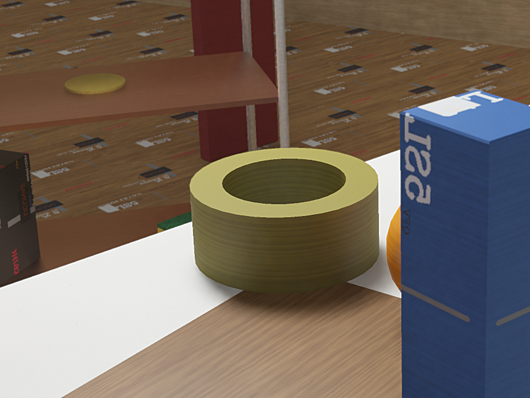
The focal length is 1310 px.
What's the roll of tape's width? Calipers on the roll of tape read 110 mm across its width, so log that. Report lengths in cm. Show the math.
Actual size: about 11.0 cm, as given
Answer: 11.0 cm
